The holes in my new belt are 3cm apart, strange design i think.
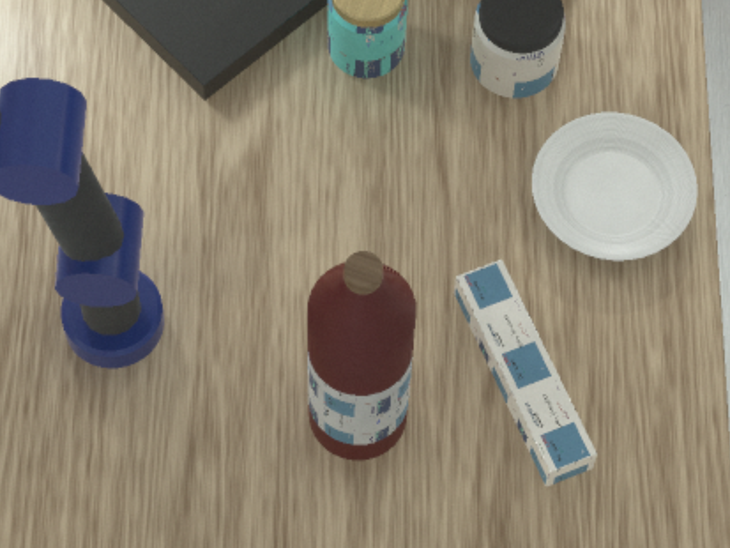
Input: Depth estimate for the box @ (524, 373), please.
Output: Approximately 205cm.
